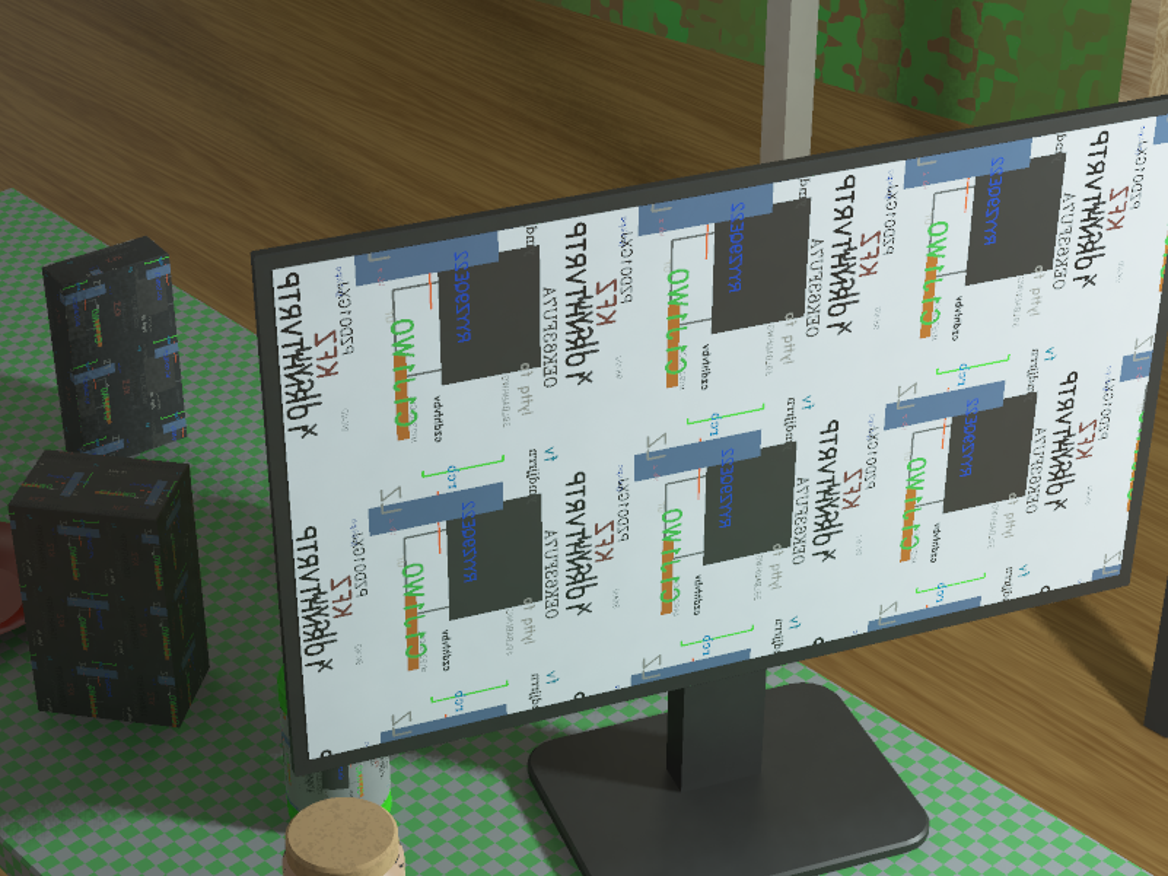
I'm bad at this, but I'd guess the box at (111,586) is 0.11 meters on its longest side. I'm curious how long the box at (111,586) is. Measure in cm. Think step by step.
Depth ≈ 157.9 cm
Edge pixels: (95, 454), (122, 720)
Apparent size = √((122 - 95)² + (720 - 454)²) = 267 px
Focal length ≈ 2390 px
Real size = depth · apparent size / focal length = 157.9 · 267 / 2390 = 17.6 cm
